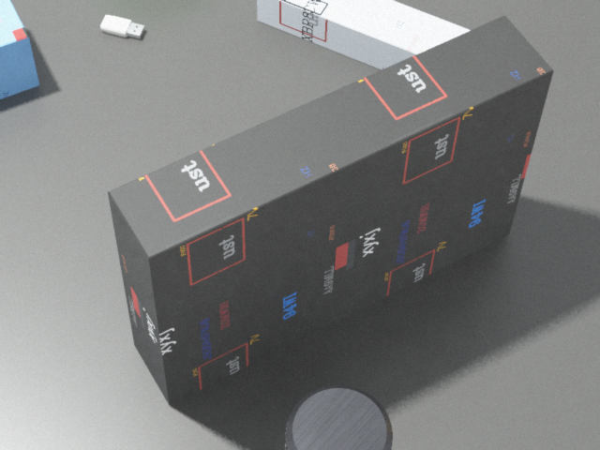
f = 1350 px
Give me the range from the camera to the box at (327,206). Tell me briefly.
The depth is 87.2 cm.
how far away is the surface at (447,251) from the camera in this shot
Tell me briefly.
The camera is 102.1 cm from the surface at (447,251).
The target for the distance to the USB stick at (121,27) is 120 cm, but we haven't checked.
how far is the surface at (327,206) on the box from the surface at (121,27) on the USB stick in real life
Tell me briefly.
Roughly 36.8 cm in a straight line.
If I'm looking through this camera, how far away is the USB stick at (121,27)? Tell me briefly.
115.7 cm or so.
